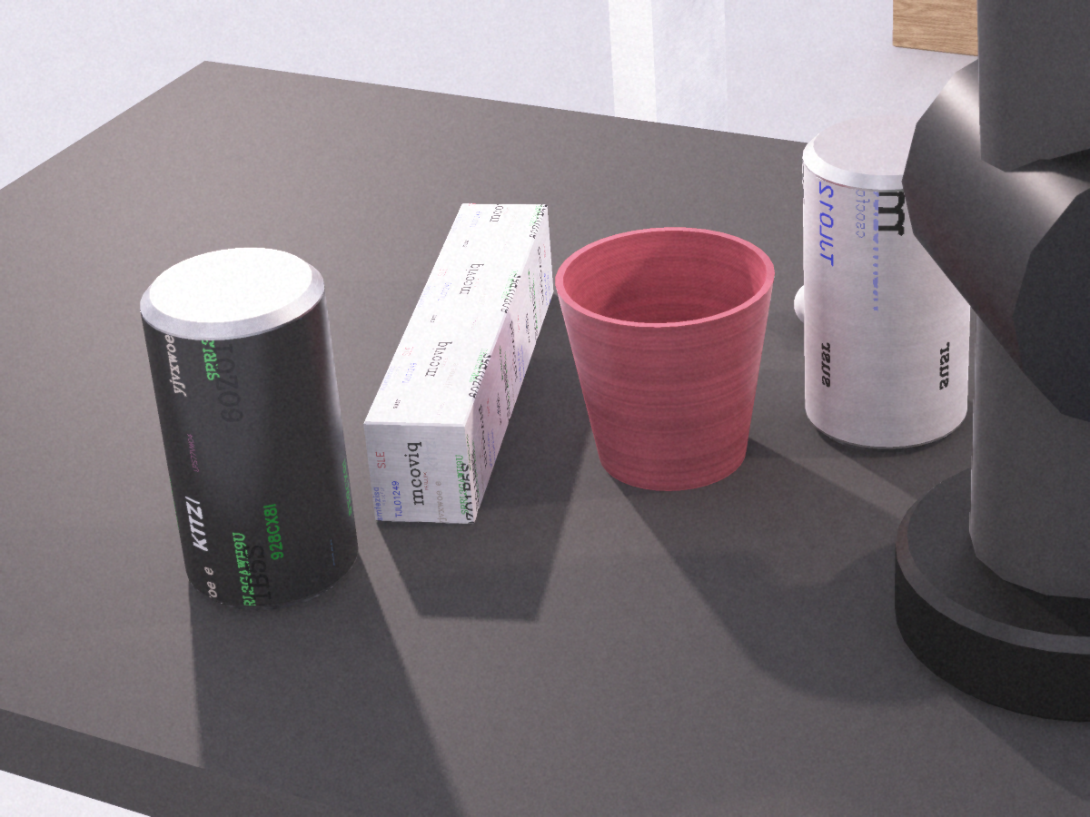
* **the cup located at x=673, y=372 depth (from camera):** 86.5 cm
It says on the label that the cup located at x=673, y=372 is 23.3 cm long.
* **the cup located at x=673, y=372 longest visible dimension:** 23.3 cm
